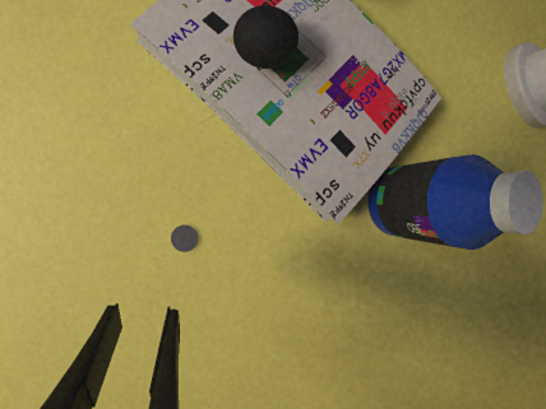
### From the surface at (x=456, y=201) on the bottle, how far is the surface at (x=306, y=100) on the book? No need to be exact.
~0.11 m

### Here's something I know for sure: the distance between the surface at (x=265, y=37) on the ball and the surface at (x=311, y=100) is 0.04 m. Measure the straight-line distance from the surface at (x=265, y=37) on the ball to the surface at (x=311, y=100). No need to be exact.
Straight line: 0.04 m.

